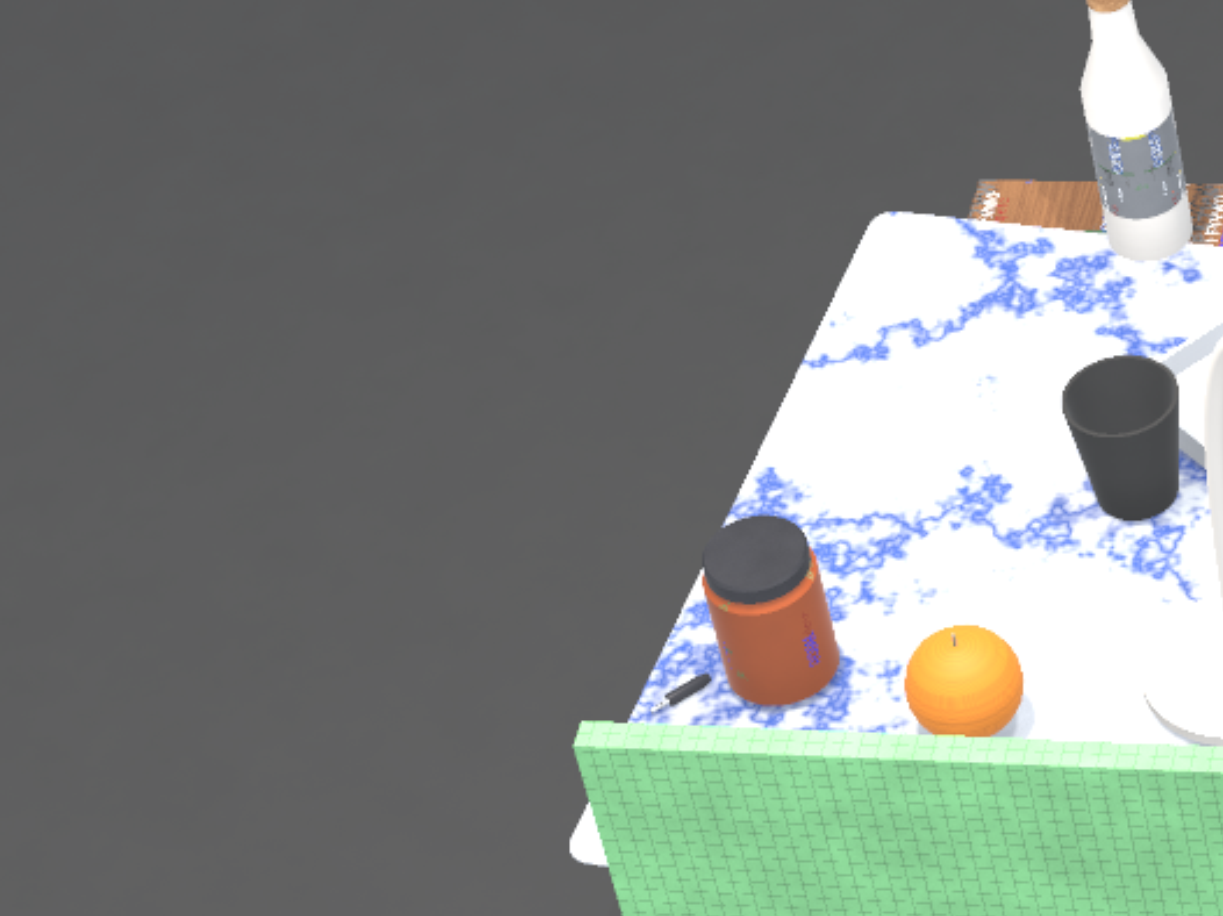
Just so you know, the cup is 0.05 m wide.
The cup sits 2.86 m from the camera.
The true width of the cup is 0.05 m.
